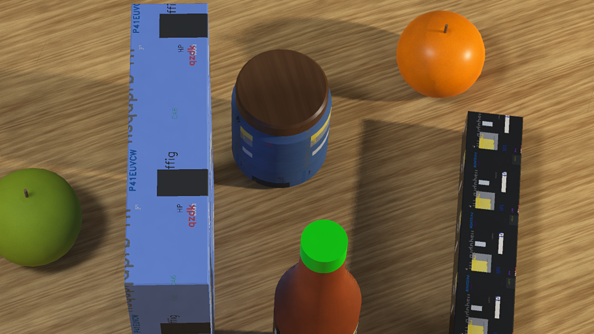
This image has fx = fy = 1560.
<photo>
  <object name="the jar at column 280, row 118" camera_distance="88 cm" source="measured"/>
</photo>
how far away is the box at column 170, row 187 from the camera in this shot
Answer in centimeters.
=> 71.5 cm
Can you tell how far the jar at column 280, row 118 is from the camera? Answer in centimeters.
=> 88 cm
